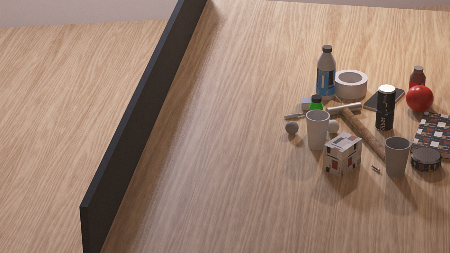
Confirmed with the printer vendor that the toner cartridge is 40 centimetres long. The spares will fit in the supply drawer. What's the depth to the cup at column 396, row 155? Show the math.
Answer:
Physical size ≈ 11.3 cm
Endpoints: (397, 136), (397, 177)
Apparent size = 177 - 136 = 41 px
Focal length ≈ 1140 px
Depth = focal length × physical size / apparent size = 1140 × 11.3 / 41 = 314.2 cm
